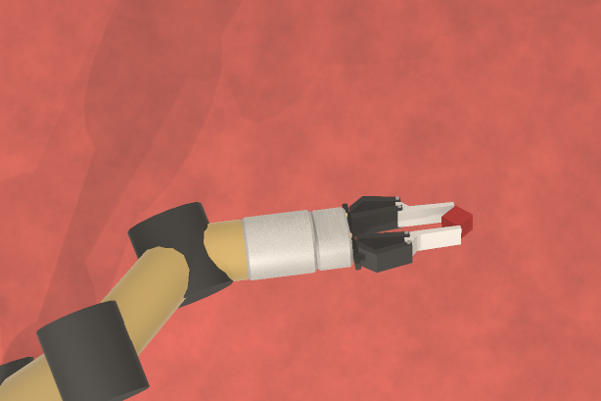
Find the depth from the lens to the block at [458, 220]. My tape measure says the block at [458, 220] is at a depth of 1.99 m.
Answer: 1.99 m
